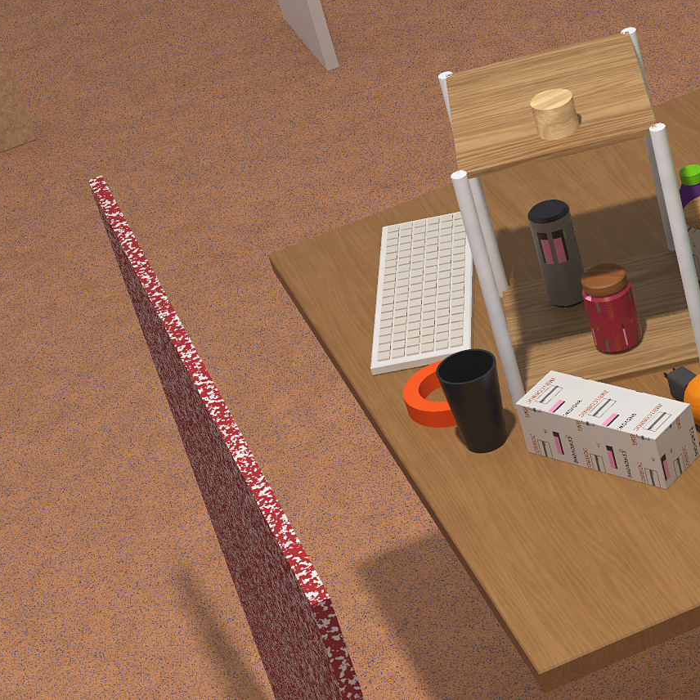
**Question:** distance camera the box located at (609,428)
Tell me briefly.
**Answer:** Roughly 2.68 m from the viewpoint.

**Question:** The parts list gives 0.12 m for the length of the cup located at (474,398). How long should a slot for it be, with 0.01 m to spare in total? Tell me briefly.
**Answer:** That comes to 0.13 m.

